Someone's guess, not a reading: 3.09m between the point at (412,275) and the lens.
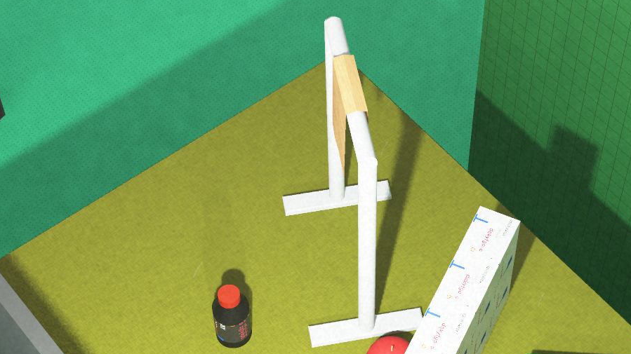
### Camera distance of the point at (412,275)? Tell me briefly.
I'd estimate 2.09m.

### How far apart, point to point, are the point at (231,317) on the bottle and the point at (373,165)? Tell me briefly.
0.37m

